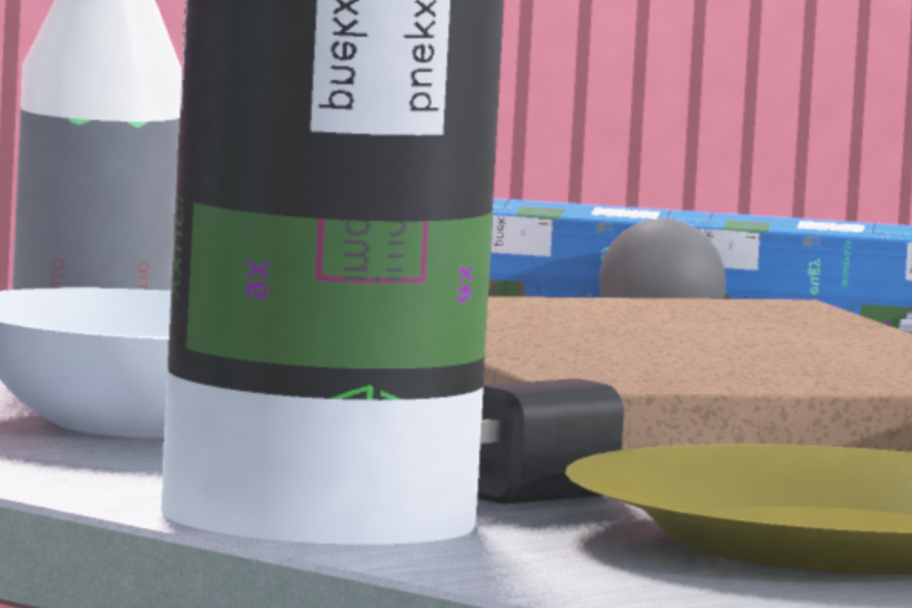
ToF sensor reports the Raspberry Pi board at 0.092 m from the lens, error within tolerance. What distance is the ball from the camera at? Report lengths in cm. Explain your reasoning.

Actual size ≈ 2.8 cm
Opposite edges: (662, 218), (662, 297)
Size in the image = 297 - 218 = 79 px
Focal length ≈ 7250 px
Distance from the camera = focal length × actual size / size in the image = 7250 × 2.8 / 79 = 257.0 cm
